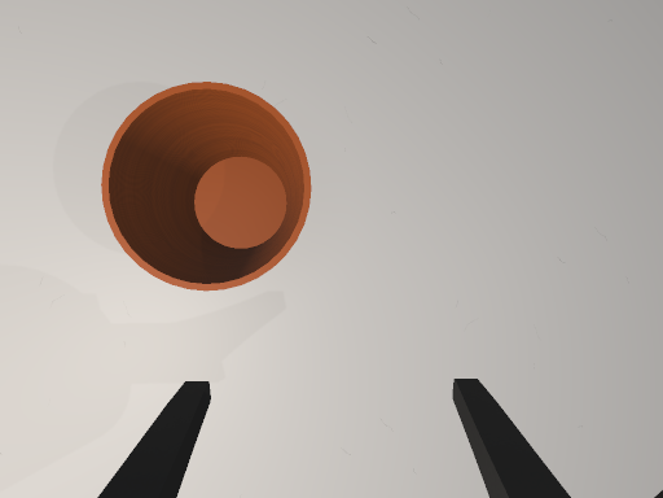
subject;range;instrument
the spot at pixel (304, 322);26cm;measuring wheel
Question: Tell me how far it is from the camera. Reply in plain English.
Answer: 26cm.

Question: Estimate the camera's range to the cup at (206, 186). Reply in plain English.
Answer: 25.3cm.

